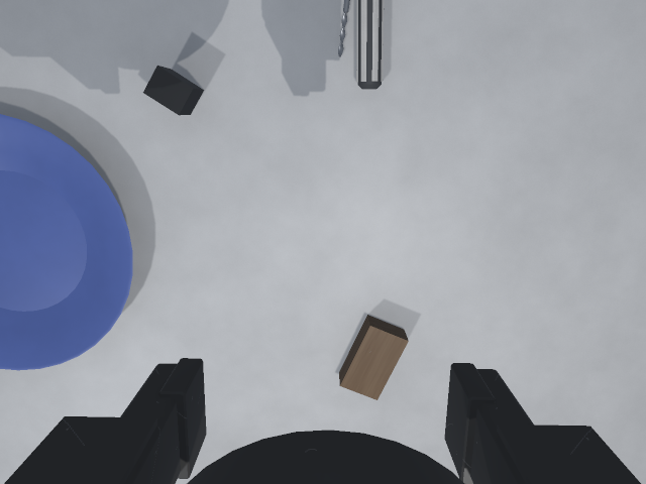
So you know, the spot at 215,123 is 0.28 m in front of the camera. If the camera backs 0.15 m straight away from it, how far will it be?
0.43 m.
